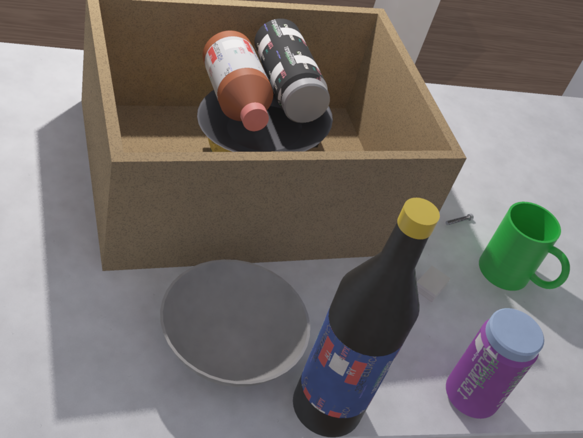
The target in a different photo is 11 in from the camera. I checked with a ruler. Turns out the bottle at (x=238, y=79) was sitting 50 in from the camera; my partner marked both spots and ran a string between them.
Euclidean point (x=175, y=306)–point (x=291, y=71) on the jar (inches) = 17
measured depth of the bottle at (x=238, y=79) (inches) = 50
